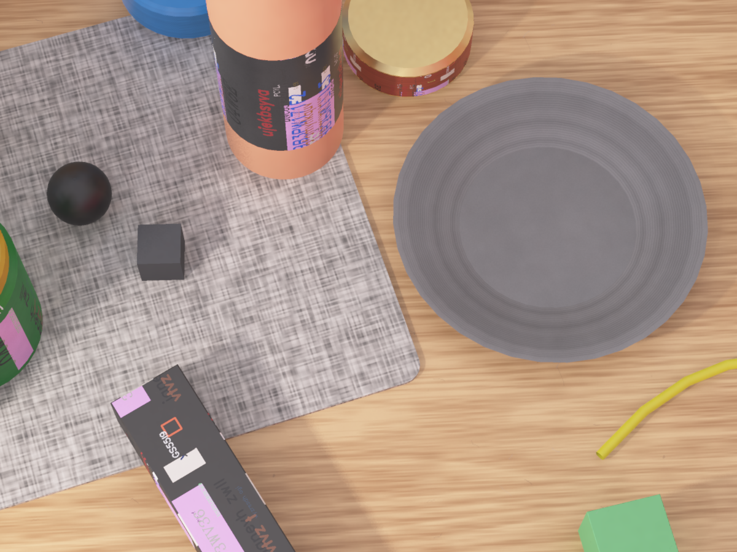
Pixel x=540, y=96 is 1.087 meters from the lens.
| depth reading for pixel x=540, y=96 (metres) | 1.087 |
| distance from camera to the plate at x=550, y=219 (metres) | 1.067 |
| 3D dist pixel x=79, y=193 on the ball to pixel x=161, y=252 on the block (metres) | 0.061 |
